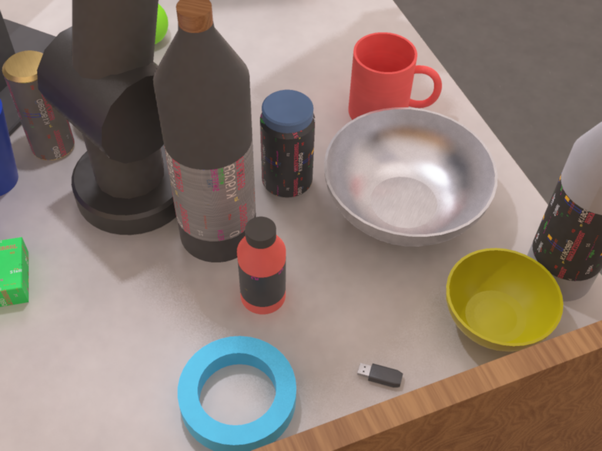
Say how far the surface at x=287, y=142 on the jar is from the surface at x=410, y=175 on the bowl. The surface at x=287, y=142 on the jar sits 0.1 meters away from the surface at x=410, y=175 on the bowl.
0.1 meters
